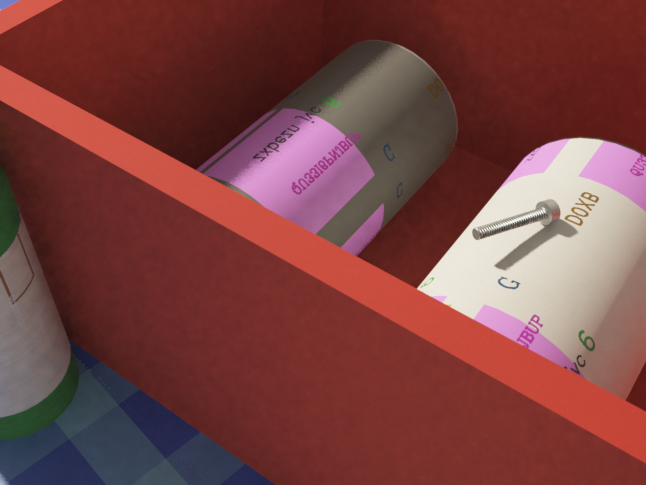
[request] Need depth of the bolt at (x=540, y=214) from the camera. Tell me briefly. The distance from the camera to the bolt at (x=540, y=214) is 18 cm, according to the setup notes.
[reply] The stated value is 18 cm.
